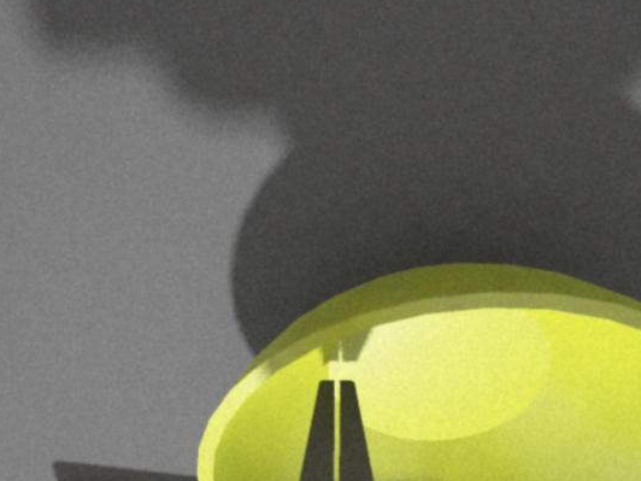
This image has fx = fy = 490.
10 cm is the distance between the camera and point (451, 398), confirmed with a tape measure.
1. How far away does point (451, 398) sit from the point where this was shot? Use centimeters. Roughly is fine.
10
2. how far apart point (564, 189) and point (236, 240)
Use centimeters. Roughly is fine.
5
